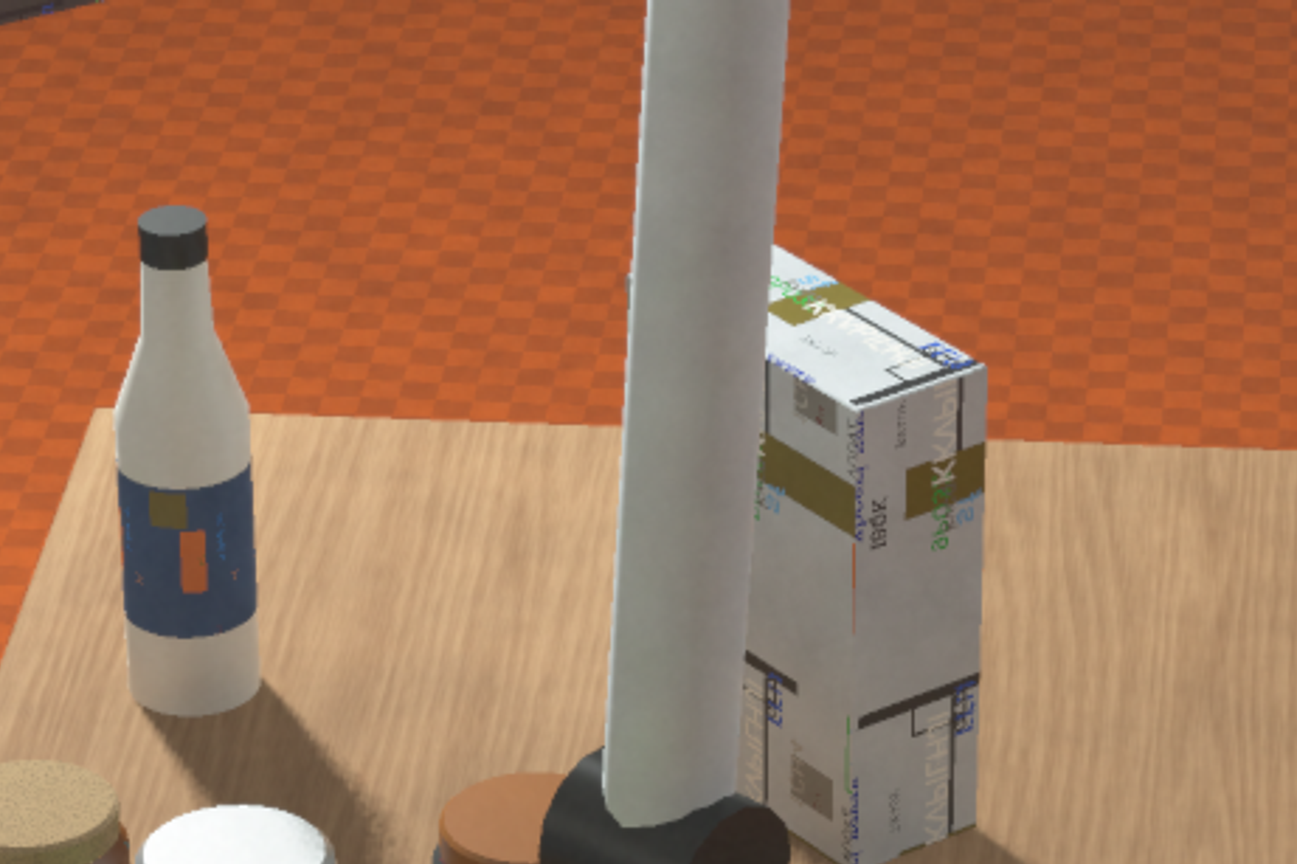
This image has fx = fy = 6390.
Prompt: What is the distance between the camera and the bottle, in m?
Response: 2.81

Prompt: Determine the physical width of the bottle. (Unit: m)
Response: 0.06

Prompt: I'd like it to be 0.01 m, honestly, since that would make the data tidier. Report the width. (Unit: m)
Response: 0.06

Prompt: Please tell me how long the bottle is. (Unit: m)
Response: 0.24

